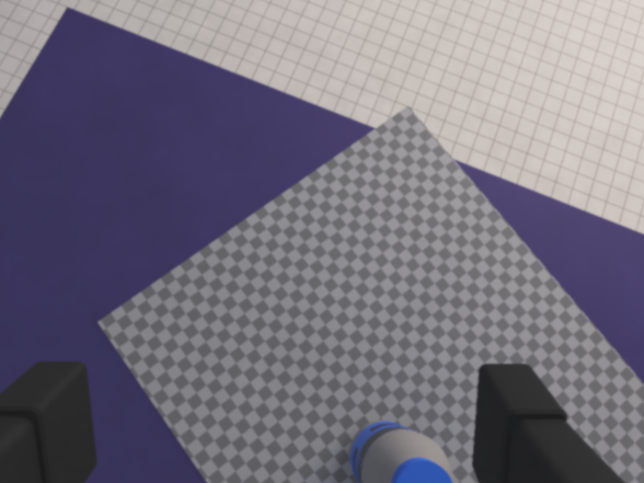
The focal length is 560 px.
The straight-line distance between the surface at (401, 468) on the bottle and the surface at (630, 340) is 26.2 cm.
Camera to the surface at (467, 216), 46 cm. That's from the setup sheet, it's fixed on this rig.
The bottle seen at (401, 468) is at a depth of 28.4 cm.
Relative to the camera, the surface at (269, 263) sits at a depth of 44.3 cm.
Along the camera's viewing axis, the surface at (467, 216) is 46 cm out.
